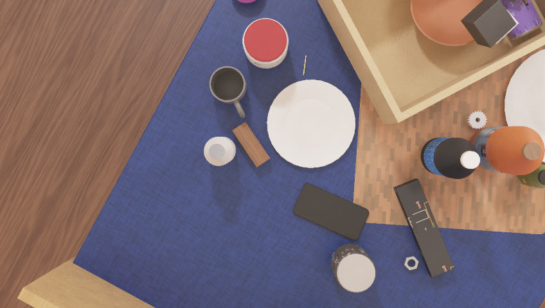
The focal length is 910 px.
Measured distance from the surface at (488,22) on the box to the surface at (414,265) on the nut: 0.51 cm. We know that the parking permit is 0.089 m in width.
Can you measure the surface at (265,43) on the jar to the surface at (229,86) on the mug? 0.17 m
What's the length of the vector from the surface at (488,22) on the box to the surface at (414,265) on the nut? About 0.51 m, going by the photo. Is 0.51 cm a typo?
